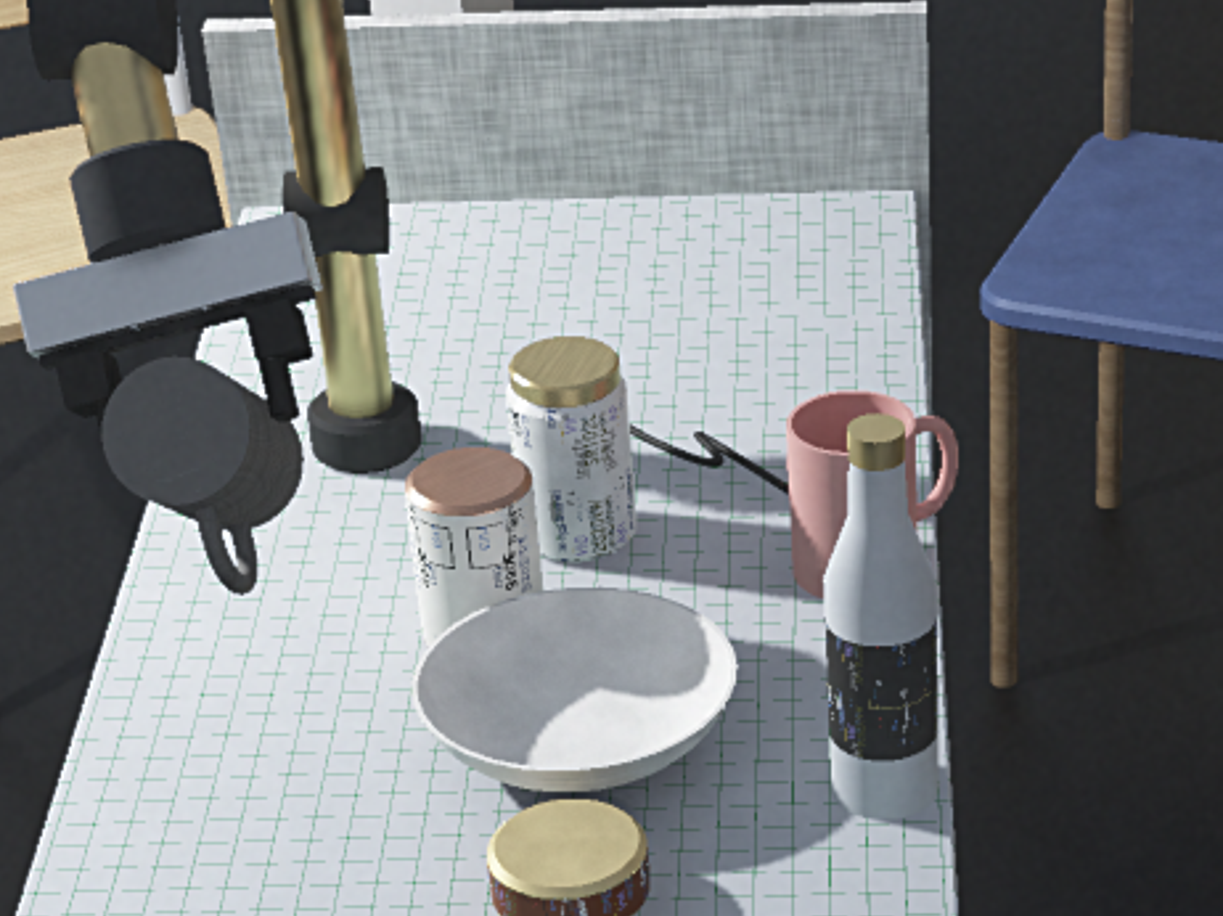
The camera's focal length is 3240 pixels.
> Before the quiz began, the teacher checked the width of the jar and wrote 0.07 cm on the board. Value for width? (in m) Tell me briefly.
About 0.07 m, going by the photo. Is 0.07 cm a typo?
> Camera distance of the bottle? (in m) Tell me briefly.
That's 1.72 m.
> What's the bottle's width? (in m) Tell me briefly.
0.06 m wide.
